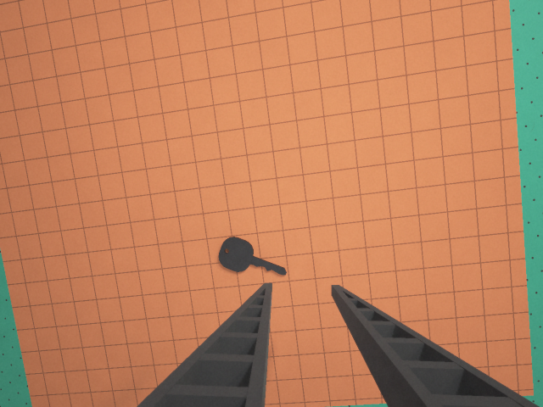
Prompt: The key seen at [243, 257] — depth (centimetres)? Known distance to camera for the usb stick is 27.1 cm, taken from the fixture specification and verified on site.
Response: 23.6 cm

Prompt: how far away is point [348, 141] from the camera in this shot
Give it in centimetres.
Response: 22.4 cm

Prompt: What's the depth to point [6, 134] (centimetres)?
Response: 24.7 cm

